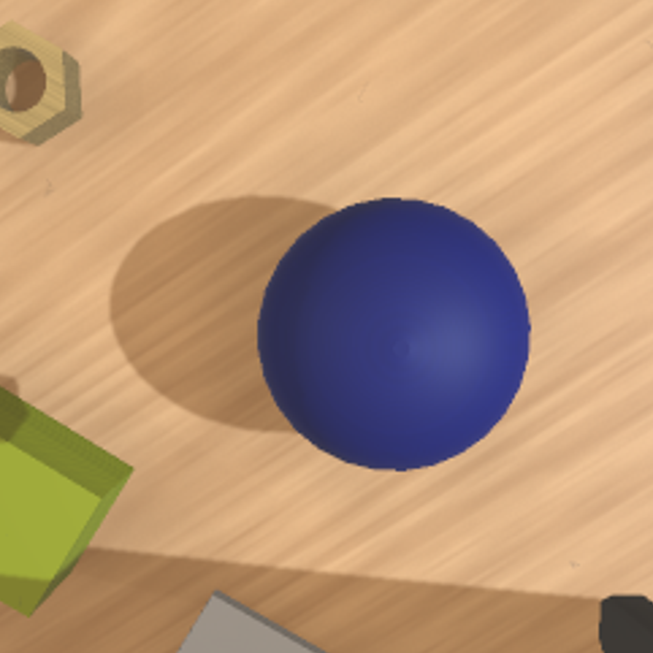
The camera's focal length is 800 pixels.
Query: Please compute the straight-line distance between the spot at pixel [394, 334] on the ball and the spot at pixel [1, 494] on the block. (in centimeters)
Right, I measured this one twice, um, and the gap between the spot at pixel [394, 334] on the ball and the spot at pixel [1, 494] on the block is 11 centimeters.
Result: 11 centimeters
